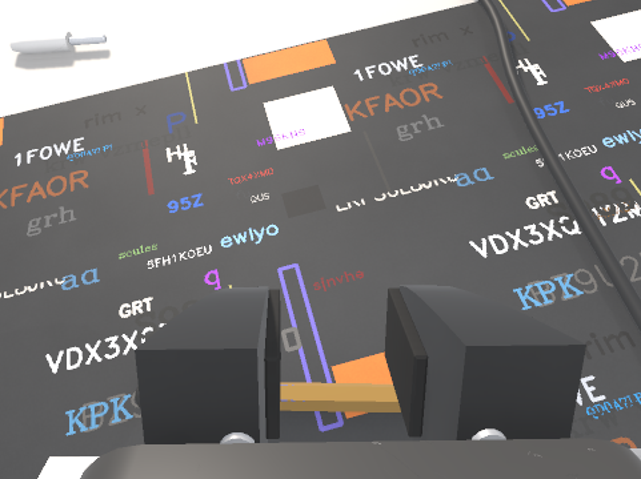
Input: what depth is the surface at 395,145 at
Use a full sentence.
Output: The camera sees the surface at 395,145 at a depth of 23.3 cm.
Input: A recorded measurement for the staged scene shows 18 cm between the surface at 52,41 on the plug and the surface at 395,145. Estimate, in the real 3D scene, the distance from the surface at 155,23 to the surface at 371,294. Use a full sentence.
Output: Measured in 3D, the distance from the surface at 155,23 to the surface at 371,294 is 19.1 cm.
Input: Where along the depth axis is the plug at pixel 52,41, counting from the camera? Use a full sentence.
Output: The range from the camera to the plug at pixel 52,41 is 28.2 cm.
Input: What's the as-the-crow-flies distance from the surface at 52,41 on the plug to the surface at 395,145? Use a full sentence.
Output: The straight-line distance between the surface at 52,41 on the plug and the surface at 395,145 is 18 cm.
